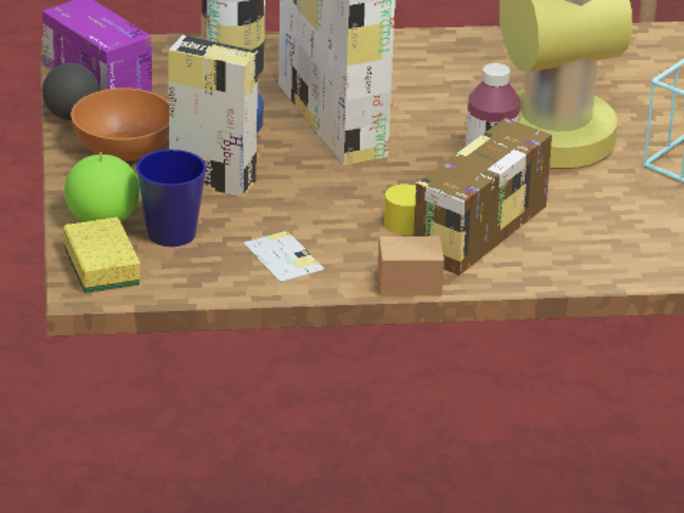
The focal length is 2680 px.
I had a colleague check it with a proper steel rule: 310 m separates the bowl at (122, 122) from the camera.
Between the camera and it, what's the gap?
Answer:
Roughly 310 centimetres. The 310 m figure must have the wrong number or unit.
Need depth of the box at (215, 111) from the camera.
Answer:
Its depth is about 295 centimetres.
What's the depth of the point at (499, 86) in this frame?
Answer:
About 300 centimetres.
